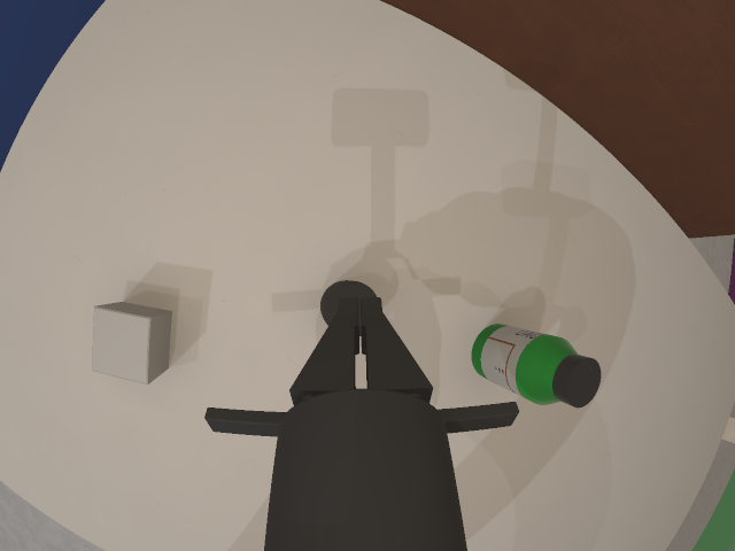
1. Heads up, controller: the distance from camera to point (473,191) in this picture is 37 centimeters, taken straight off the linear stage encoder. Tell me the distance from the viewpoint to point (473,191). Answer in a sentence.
The depth is 37 centimeters.
